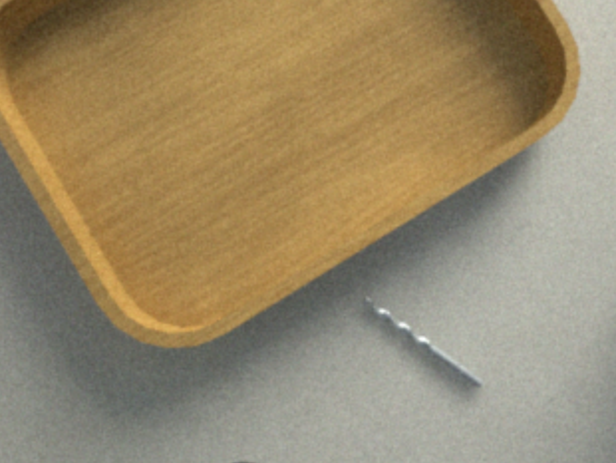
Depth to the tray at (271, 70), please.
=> about 22.5 cm
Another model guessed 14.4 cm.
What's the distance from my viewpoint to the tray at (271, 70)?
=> about 22.5 cm
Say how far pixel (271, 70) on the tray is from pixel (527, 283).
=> about 12.6 cm
